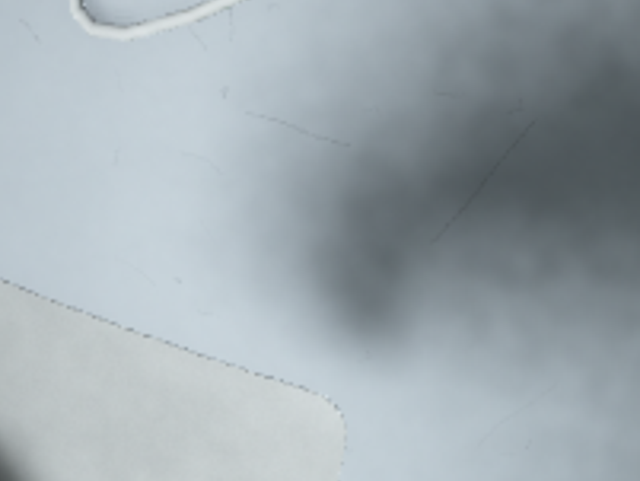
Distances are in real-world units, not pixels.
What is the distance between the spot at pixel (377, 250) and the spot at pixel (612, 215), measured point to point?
roughly 2.2 inches
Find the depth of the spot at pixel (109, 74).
roughly 7.5 inches
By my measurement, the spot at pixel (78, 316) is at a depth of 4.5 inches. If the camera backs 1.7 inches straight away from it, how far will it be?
6.2 inches
